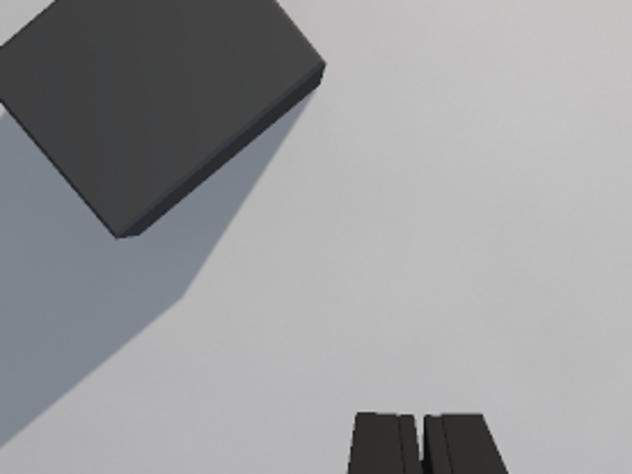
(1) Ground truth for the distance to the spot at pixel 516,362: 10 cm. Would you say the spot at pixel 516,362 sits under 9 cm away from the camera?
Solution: No
